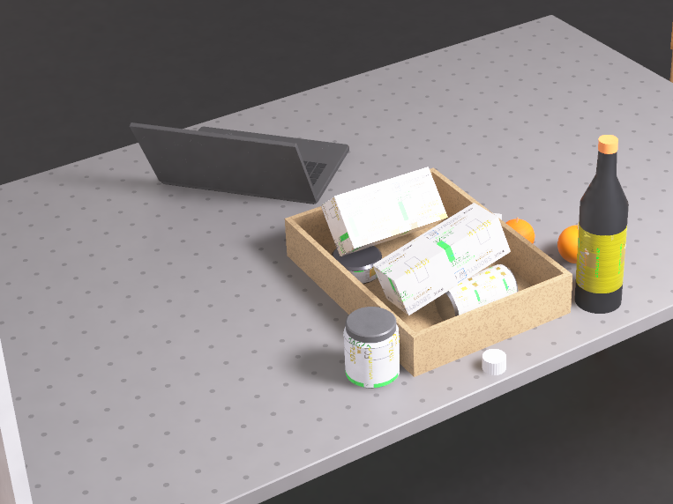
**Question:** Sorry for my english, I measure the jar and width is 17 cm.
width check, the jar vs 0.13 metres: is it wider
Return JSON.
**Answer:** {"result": true}

